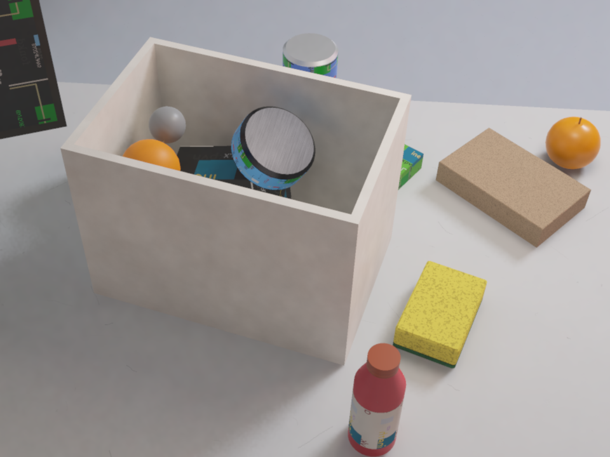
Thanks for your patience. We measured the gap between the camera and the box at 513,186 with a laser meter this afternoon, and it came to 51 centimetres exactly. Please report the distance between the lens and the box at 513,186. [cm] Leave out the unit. 51
